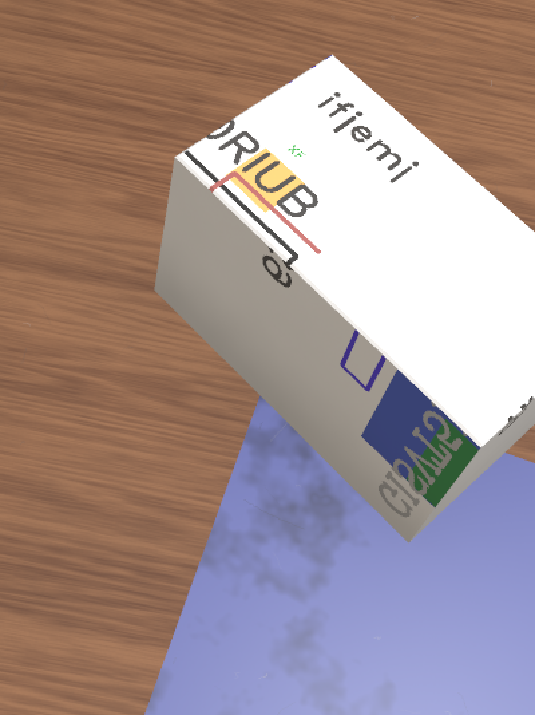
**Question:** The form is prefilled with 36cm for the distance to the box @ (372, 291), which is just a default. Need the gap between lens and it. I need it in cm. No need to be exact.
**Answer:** ~34cm

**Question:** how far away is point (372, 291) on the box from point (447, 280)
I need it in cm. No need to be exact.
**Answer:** ~2cm

